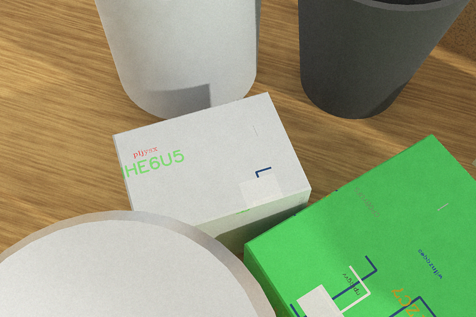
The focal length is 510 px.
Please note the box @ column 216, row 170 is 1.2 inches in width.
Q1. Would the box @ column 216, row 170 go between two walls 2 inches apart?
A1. yes

